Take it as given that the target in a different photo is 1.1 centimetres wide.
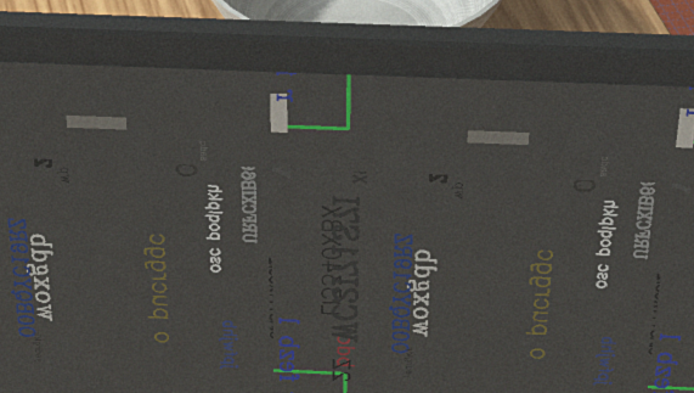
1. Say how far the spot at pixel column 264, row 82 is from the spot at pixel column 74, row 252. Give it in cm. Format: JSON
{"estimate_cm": 7}
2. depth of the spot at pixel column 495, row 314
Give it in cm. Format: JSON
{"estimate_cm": 56.8}
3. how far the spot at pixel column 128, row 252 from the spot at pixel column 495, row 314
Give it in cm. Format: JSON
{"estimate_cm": 9}
